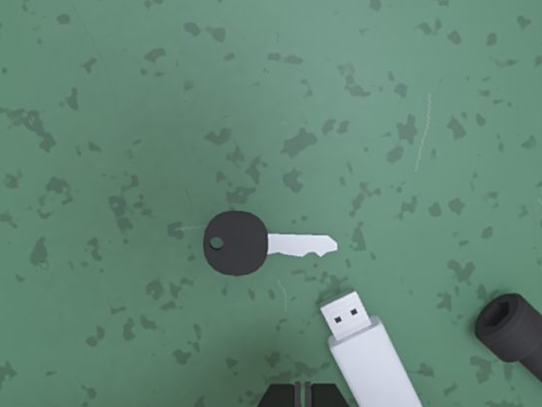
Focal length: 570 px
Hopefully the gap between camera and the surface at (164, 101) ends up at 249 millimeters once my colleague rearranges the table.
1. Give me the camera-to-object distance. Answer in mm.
Around 166 millimeters.
